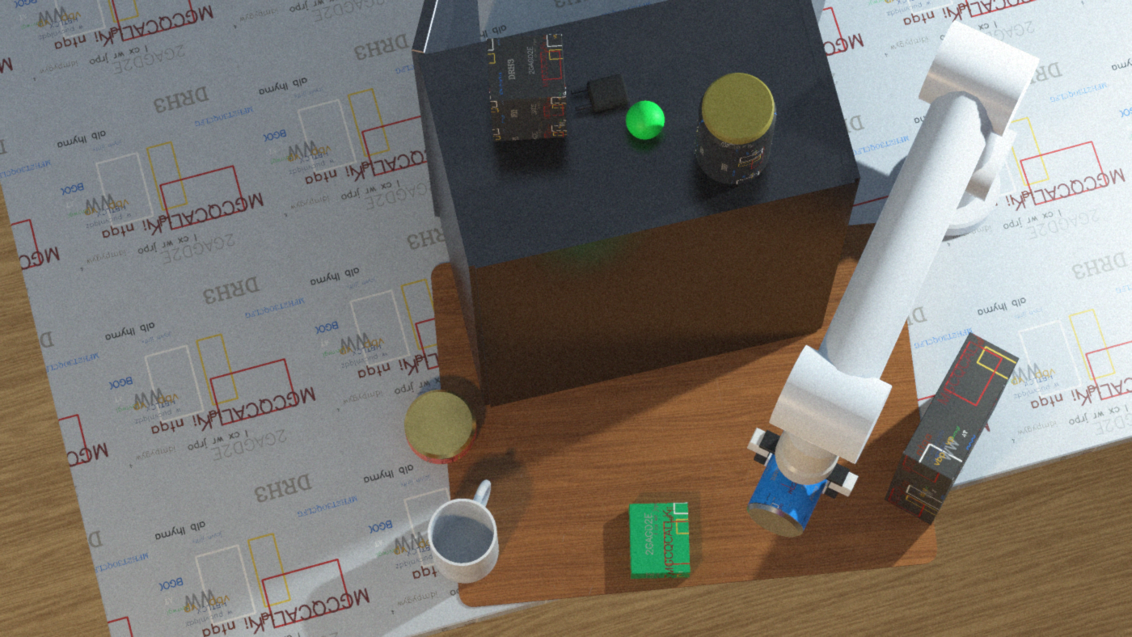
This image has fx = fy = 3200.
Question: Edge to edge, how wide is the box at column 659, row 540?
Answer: 7 centimeters

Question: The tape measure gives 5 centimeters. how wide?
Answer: 5 centimeters

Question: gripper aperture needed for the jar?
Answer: 6 centimeters

